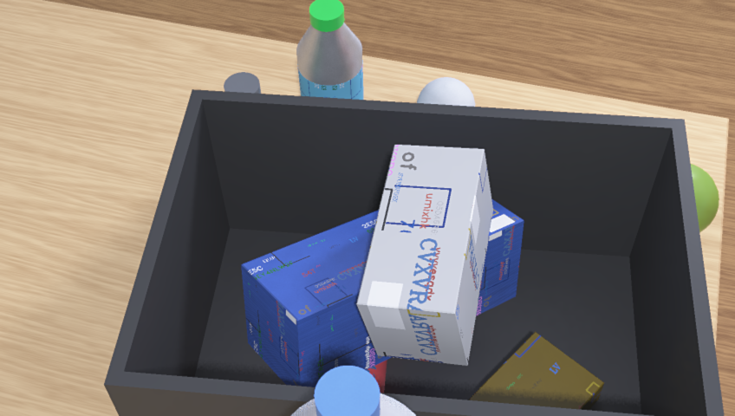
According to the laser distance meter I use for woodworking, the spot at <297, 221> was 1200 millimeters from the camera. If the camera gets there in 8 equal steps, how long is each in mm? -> 150 millimeters
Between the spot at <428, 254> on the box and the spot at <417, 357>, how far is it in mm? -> roughly 113 millimeters
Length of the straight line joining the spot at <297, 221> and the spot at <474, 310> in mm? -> roughly 342 millimeters
